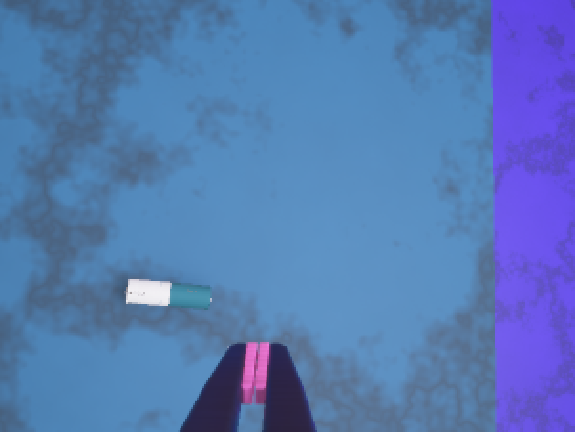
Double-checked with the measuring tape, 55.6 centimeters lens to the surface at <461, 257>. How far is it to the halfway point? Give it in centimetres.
Going by the figure you gave, it's 27.8 centimeters.

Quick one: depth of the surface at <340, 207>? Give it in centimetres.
53.9 centimeters from the camera.

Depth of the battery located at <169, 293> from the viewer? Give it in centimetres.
49.2 centimeters.

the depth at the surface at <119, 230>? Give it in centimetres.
50.3 centimeters from the camera.

